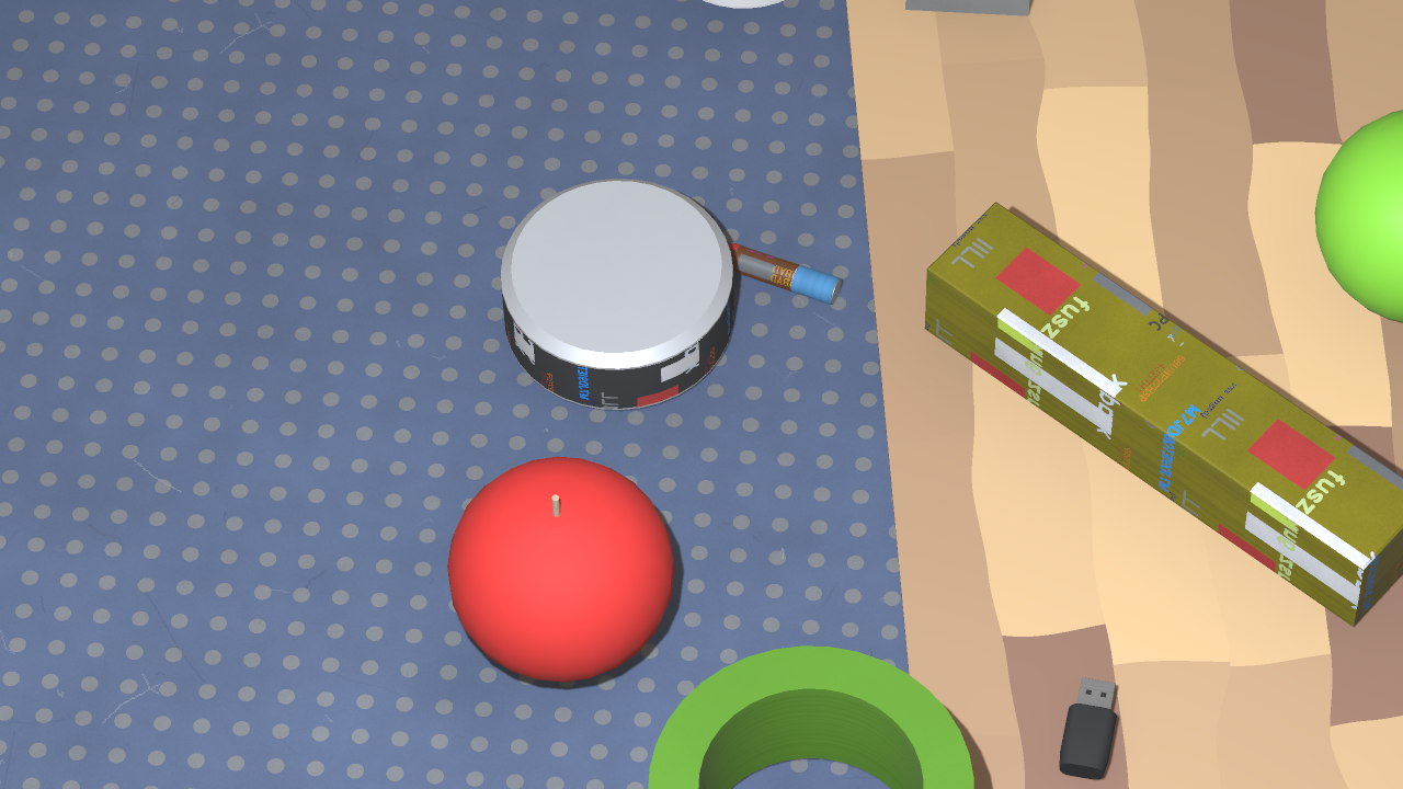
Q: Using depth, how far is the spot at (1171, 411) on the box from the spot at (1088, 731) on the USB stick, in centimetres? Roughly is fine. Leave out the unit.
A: 12
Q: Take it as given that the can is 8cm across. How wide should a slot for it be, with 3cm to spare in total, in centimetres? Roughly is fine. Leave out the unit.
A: 11
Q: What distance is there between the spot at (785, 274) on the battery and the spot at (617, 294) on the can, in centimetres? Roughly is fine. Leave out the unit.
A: 7
